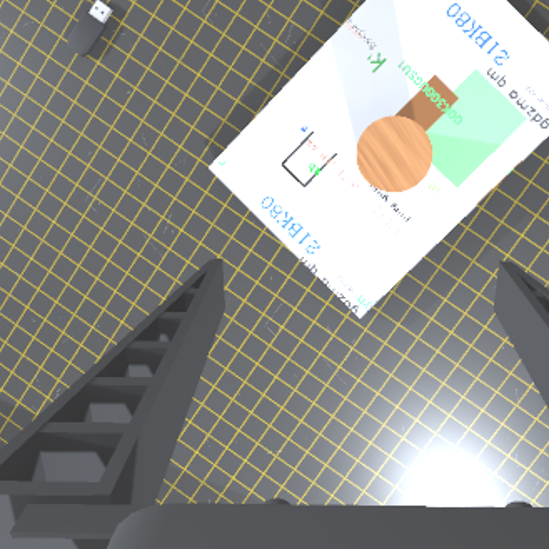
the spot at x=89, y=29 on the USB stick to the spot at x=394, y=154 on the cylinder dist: 253 mm.
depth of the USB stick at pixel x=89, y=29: 401 mm.
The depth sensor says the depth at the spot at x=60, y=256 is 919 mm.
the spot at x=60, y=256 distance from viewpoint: 919 mm.
